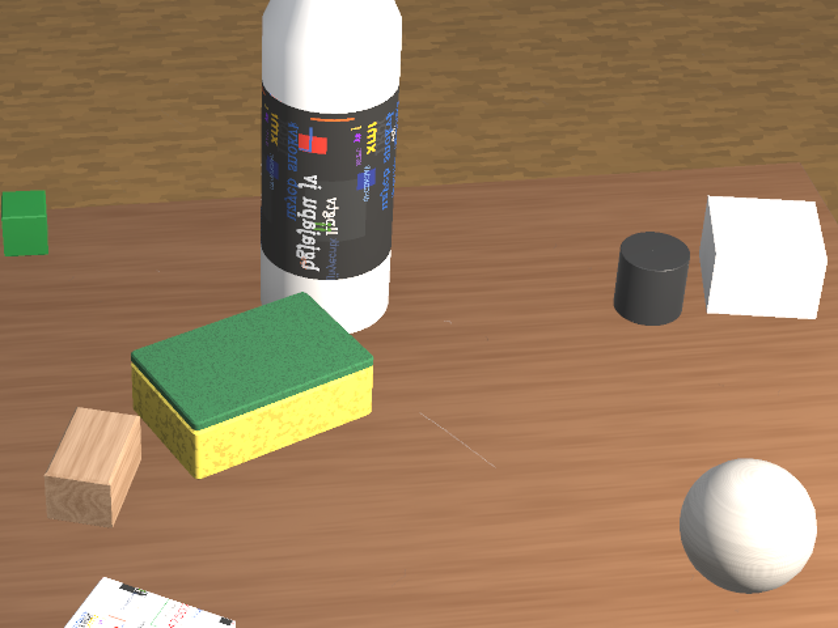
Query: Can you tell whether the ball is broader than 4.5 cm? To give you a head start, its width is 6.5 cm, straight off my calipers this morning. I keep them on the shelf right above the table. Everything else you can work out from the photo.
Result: Yes
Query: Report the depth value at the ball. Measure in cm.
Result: 102.3 cm
